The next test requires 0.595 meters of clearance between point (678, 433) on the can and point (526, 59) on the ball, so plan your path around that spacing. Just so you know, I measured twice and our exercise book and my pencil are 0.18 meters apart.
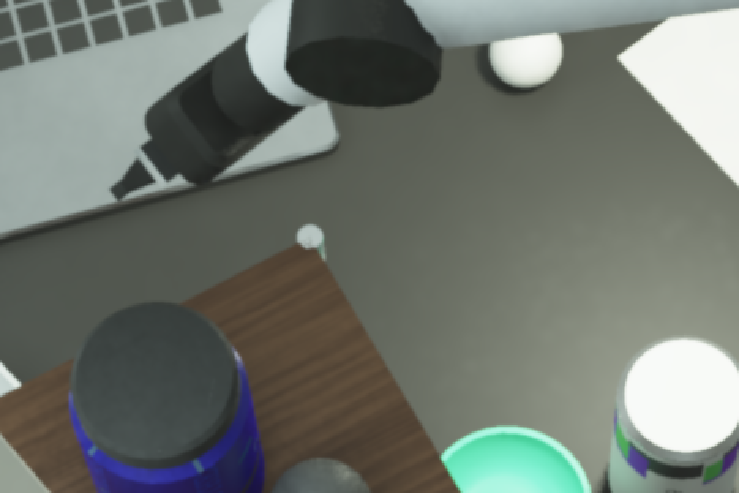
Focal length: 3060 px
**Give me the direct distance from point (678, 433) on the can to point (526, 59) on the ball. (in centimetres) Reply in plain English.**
In the real scene, point (678, 433) on the can and point (526, 59) on the ball are separated by 27.3 cm, point to point.

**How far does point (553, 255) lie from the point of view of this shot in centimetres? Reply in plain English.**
The distance from the camera to point (553, 255) is 166.4 cm.

